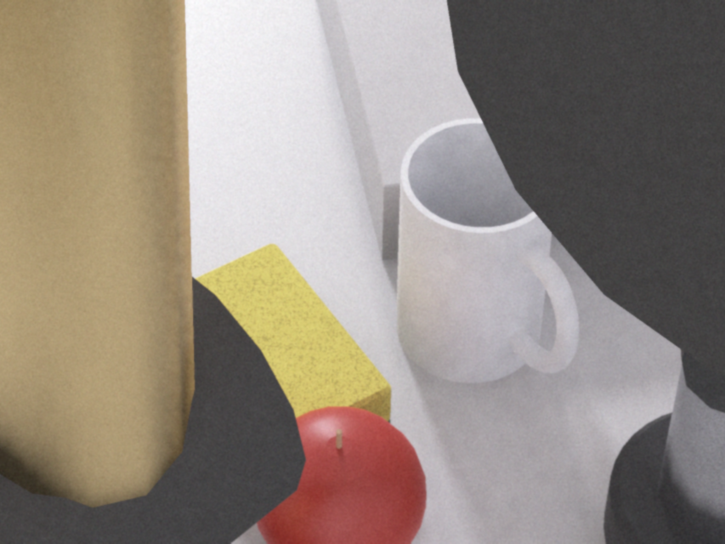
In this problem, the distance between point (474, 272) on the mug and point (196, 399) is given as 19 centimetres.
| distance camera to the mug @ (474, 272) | 72 centimetres. |
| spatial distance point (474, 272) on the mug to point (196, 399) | 19 centimetres. |
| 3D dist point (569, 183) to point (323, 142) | 56 centimetres. |
